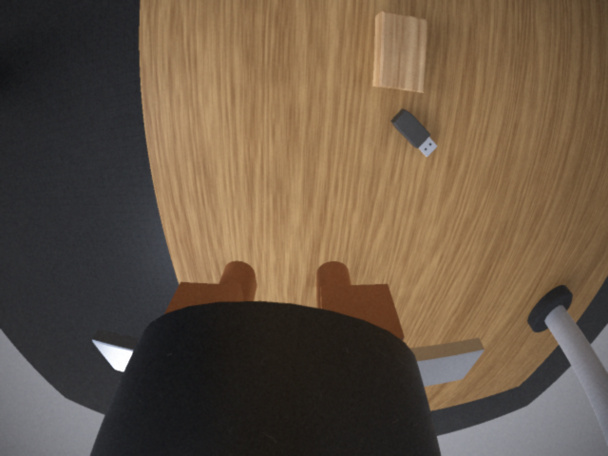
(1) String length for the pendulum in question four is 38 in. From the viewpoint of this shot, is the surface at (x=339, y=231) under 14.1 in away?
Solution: yes
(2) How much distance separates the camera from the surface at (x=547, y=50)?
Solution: approx. 5.3 in
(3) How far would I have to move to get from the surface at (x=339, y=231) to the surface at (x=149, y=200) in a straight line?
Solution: approx. 43.8 in
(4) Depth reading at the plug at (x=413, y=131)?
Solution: approx. 6.9 in
